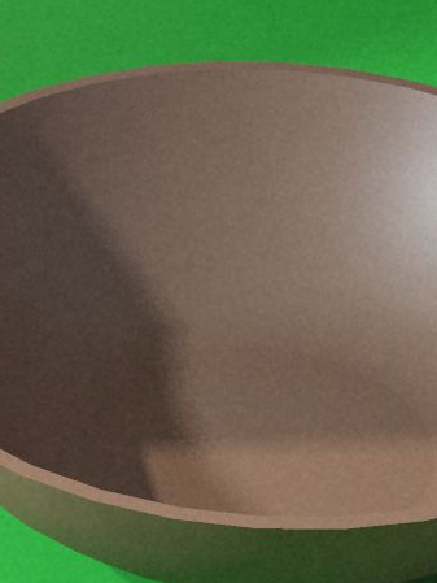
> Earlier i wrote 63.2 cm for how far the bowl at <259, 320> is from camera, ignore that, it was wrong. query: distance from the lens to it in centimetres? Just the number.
54.3
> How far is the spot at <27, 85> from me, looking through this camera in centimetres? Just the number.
62.3
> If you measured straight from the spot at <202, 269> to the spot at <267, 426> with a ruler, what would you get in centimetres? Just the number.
4.2
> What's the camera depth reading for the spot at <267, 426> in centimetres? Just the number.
51.6
